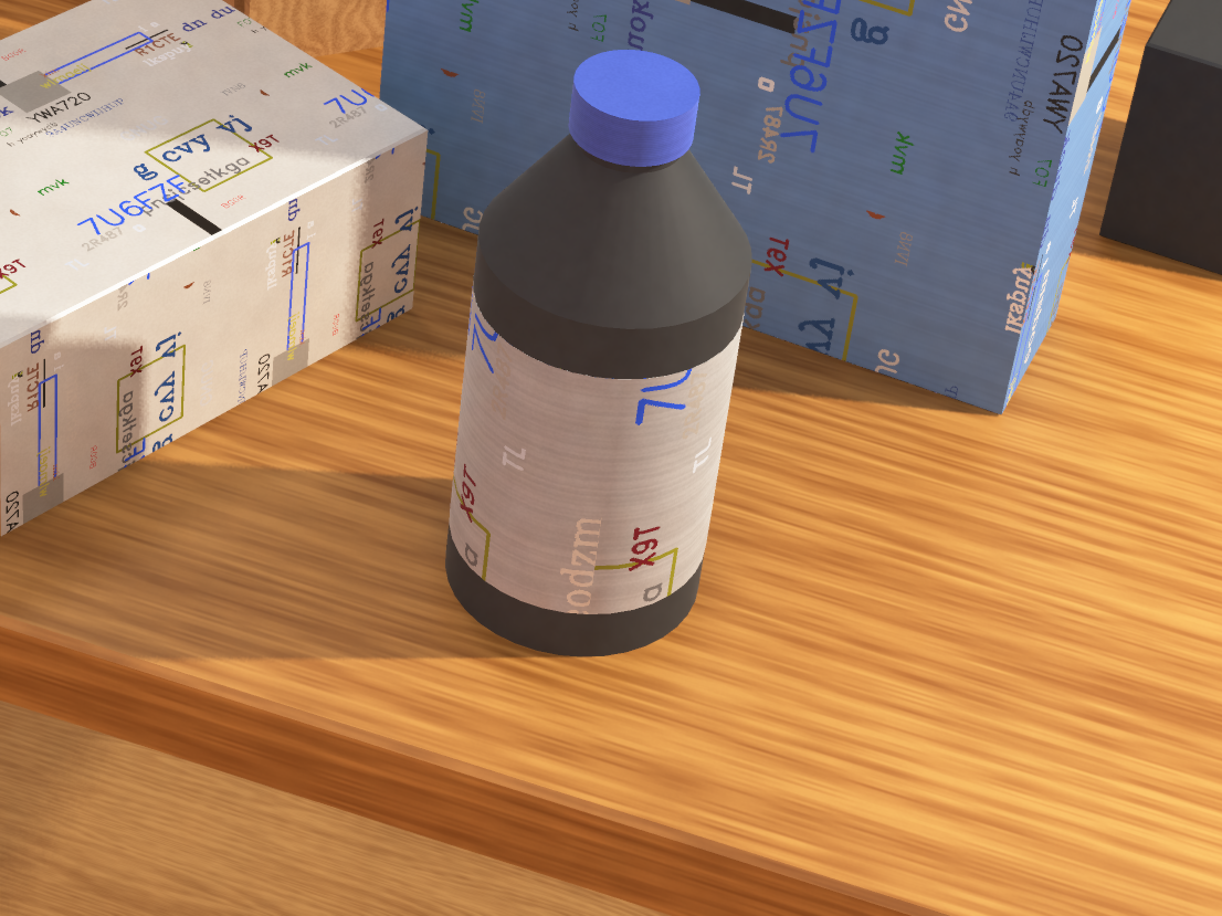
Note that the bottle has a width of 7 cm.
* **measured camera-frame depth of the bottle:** 87 cm
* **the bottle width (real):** 7 cm
